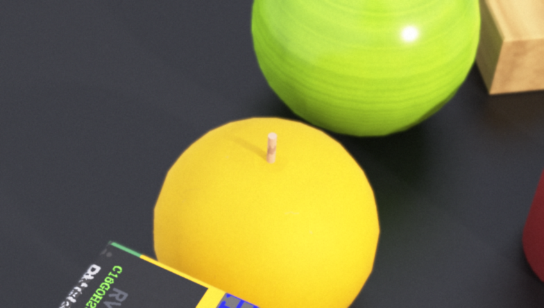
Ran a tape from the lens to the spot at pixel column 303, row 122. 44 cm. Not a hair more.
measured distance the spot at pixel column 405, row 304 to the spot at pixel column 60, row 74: 16 cm
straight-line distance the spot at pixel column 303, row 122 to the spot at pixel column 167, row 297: 15 cm
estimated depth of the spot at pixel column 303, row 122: 44 cm
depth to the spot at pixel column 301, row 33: 39 cm
